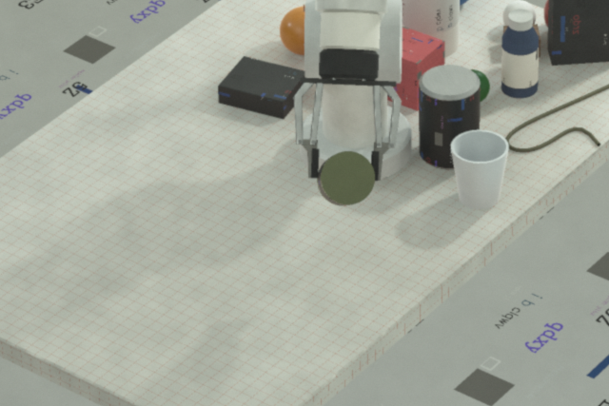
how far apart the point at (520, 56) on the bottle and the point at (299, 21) My estimate is 0.29 meters.
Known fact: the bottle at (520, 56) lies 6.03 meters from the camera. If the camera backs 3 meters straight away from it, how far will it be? It works out to 9.03 meters.
